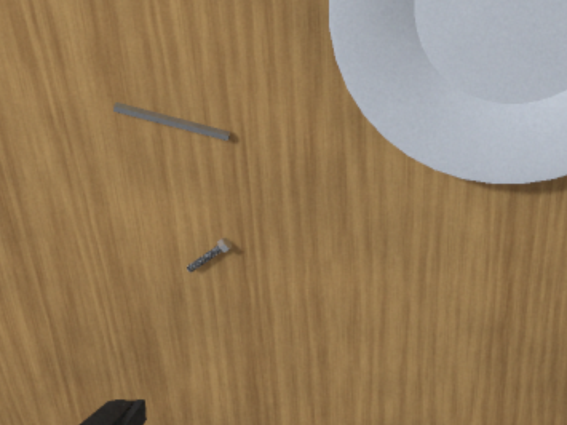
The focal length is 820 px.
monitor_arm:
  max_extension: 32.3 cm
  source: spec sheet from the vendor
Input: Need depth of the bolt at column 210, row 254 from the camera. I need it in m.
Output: 0.406 meters.
